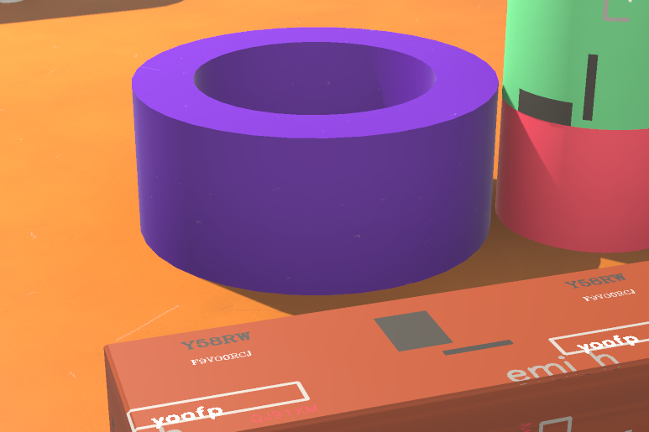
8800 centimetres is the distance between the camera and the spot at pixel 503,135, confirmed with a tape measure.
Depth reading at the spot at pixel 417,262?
36 centimetres
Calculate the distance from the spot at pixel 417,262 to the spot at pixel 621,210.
7 centimetres
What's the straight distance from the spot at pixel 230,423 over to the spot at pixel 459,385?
5 centimetres
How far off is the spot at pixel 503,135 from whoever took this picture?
I think there's been a mix-up: it looks like 40 centimetres, not 8800 centimetres.
